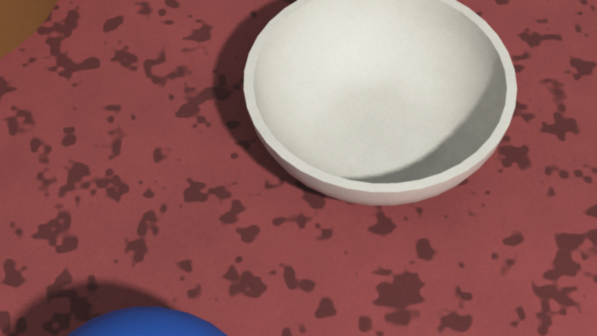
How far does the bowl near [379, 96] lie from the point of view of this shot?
The bowl near [379, 96] sits about 38.8 cm away.

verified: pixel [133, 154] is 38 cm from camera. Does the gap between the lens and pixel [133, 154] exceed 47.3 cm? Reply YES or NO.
NO

